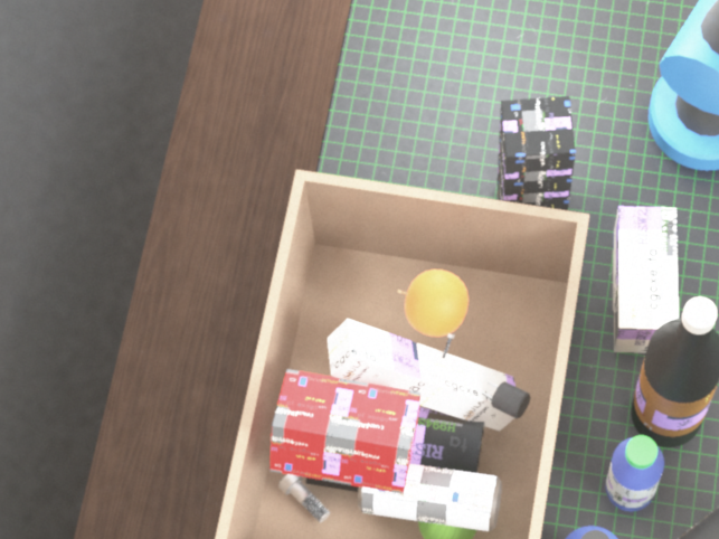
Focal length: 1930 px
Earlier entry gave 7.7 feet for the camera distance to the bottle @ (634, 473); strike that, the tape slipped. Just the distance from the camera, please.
The distance between the lens and the bottle @ (634, 473) is 6.2 feet.

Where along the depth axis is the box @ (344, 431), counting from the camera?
Along the camera's viewing axis, the box @ (344, 431) is 6 feet out.

